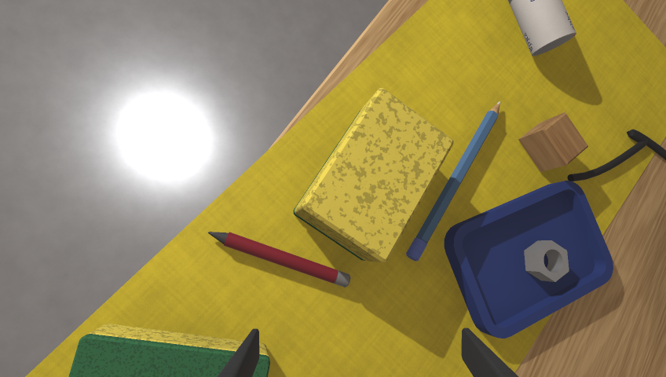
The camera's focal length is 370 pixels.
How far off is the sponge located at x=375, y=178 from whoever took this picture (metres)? ~0.22 m.
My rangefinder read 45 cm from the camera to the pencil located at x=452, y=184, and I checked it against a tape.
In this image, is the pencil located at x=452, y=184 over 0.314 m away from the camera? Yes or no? Yes.
